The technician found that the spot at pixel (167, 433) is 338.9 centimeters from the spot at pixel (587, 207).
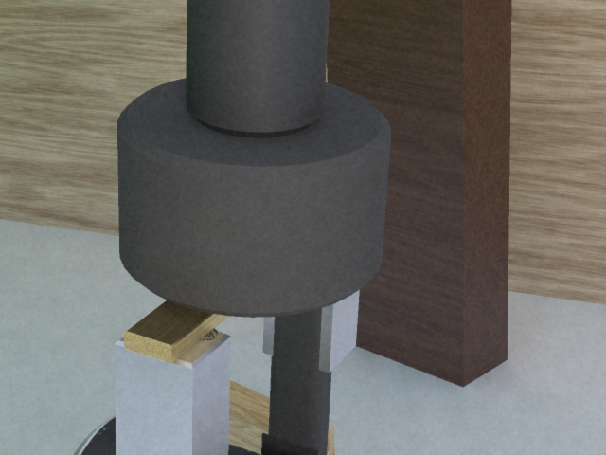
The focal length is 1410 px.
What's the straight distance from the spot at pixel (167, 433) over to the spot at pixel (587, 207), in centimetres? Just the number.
338.9
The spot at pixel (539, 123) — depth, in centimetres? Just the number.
380.6
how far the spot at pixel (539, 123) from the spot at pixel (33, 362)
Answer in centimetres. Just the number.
149.5
